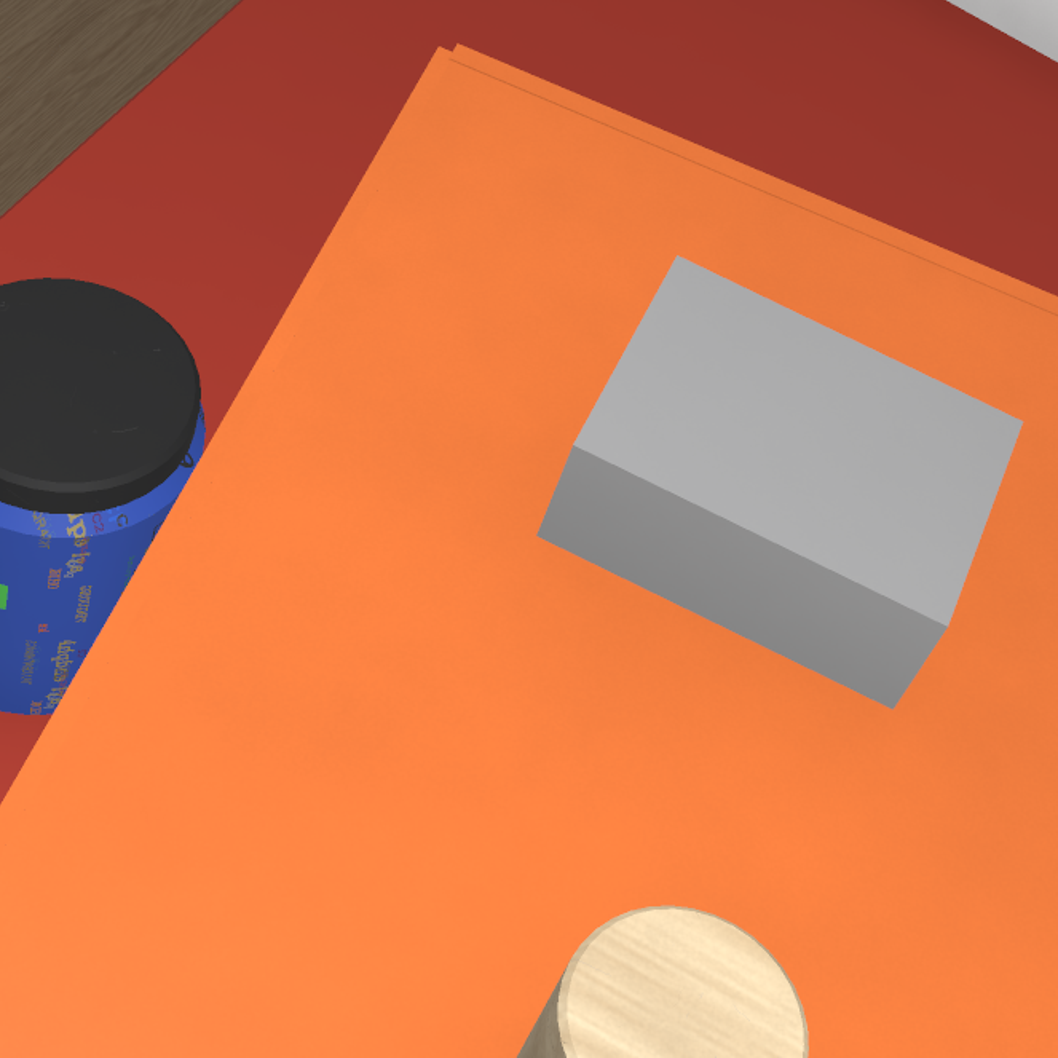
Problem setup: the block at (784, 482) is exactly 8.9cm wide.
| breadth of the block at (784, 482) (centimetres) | 8.9 |
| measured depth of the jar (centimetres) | 80.8 |
